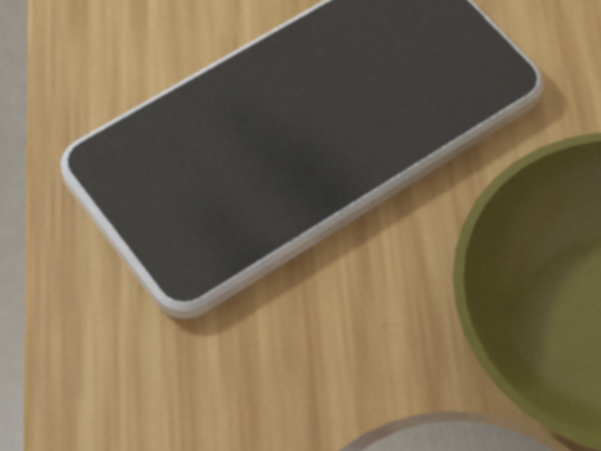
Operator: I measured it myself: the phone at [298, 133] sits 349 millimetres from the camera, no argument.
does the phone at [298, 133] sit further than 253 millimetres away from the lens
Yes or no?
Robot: Yes.
